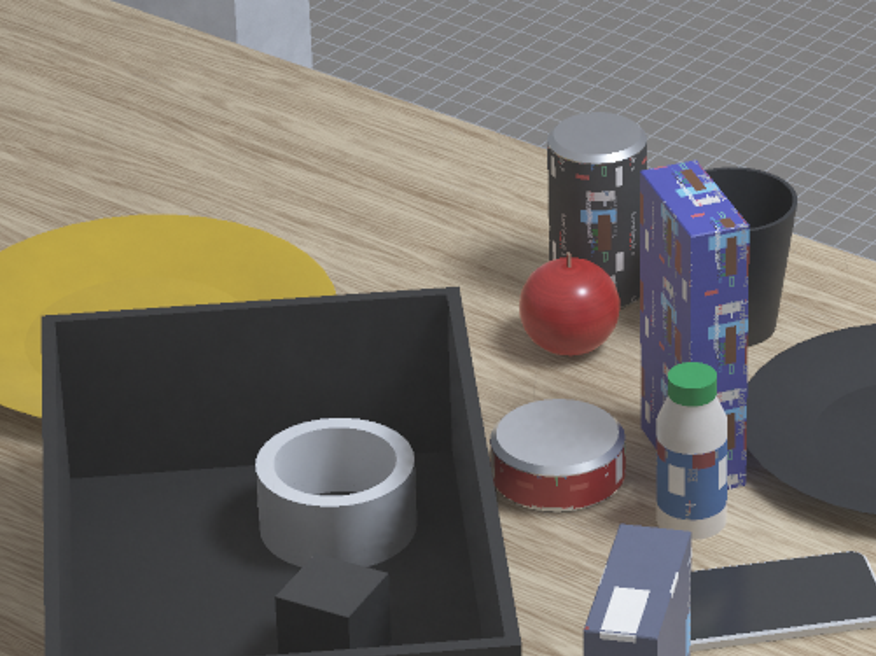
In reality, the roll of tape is 0.1m wide.
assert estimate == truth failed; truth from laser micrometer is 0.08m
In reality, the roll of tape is 0.08m wide.
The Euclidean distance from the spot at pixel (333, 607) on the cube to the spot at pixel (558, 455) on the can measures 0.19m.
